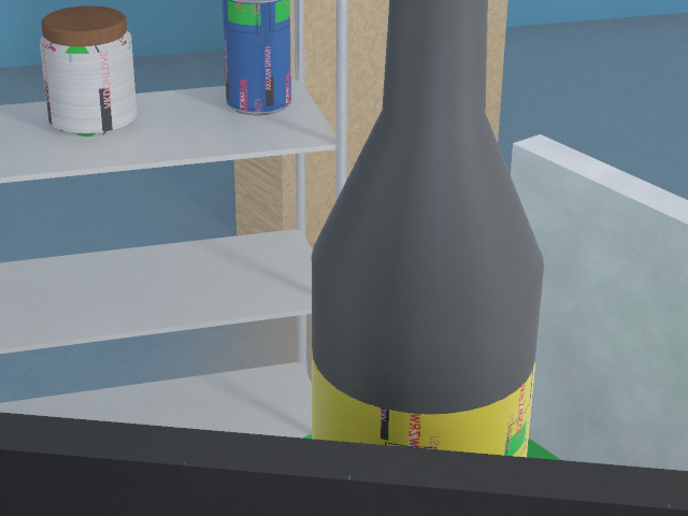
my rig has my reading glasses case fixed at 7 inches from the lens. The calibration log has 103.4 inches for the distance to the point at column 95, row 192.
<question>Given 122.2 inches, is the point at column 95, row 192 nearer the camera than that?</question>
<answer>Yep.</answer>
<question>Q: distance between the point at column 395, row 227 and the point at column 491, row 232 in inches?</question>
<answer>1.1 inches.</answer>
